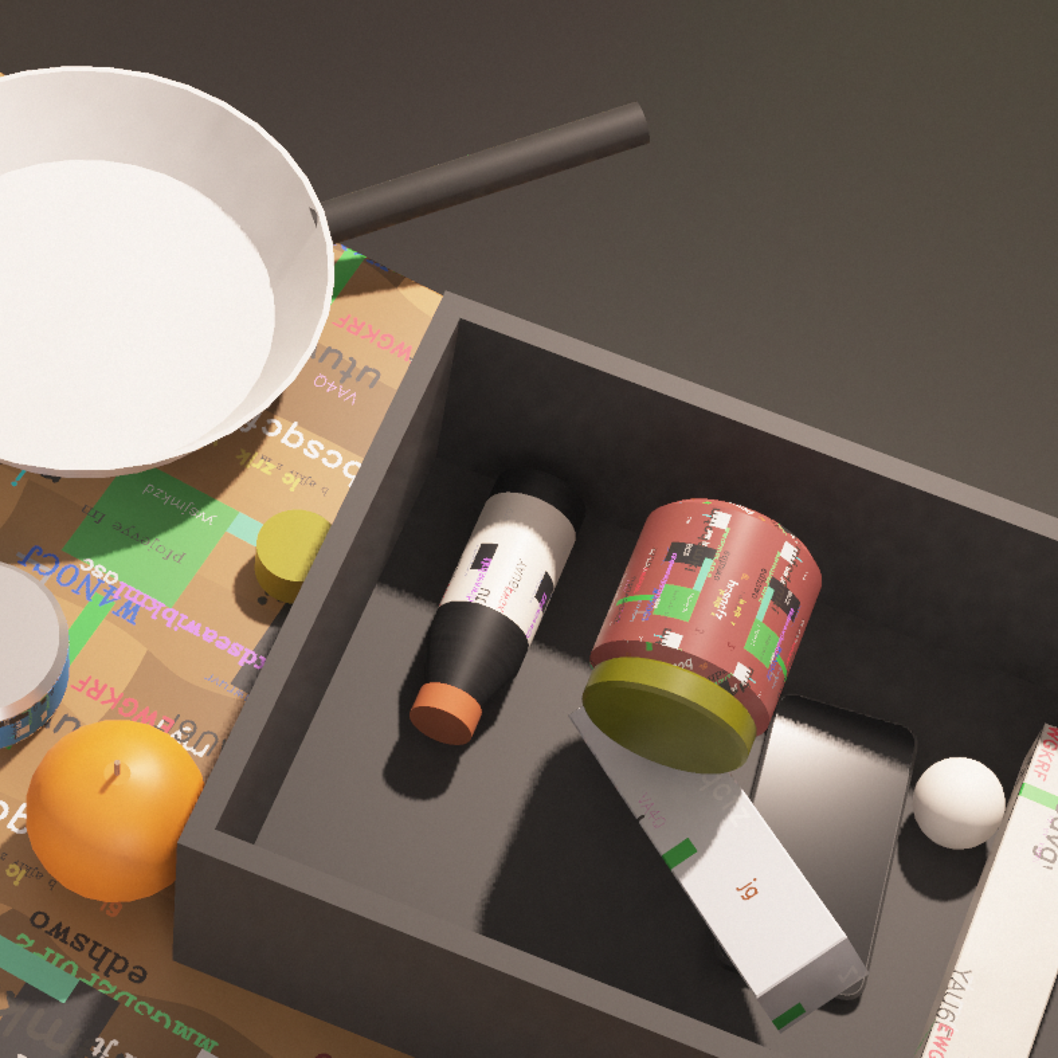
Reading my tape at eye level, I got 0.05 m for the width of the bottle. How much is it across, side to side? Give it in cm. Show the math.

Physical span ≈ 5.0 cm, as given
No estimate is needed, so the answer is 5.0 cm.
